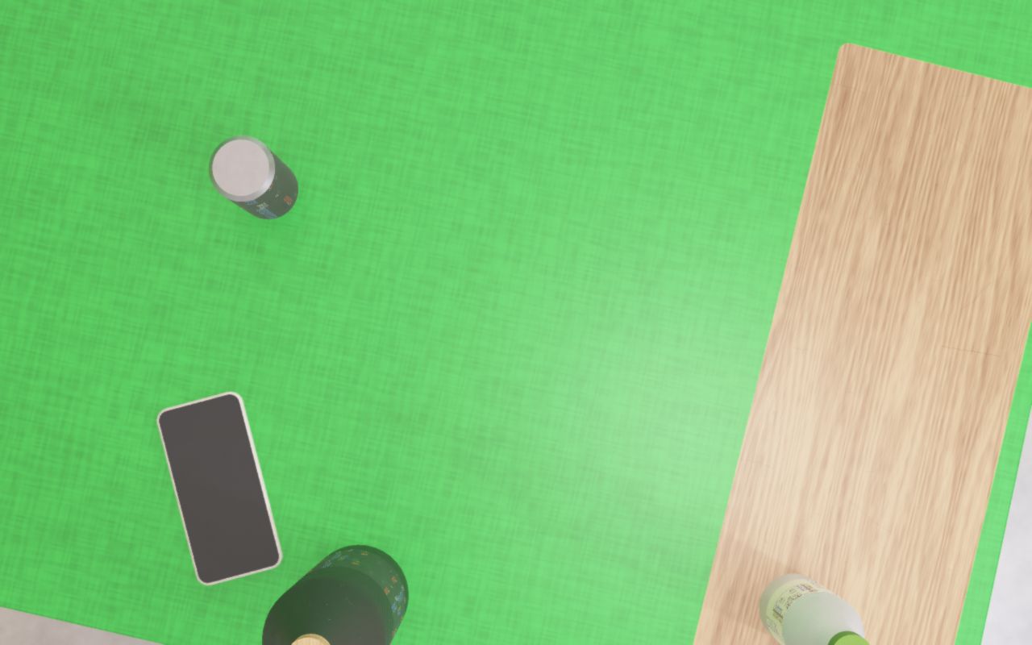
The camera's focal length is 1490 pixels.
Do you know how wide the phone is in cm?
I'd say 7.7 cm.
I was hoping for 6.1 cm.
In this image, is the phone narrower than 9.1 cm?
yes
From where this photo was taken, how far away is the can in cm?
118 cm from the camera.
